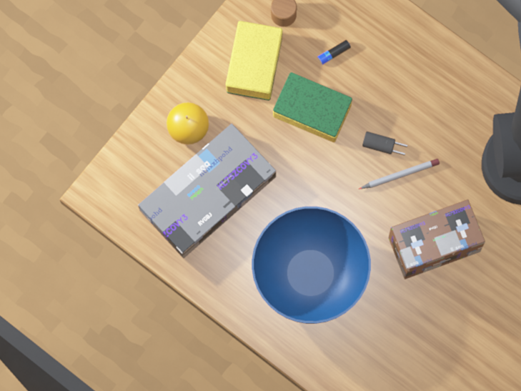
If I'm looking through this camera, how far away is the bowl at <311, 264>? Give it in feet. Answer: 9.1 ft.
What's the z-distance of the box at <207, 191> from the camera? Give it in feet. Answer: 9.1 ft.
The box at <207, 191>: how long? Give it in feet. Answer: 0.6 ft.
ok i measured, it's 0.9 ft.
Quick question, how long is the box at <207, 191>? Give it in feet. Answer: 0.9 ft.
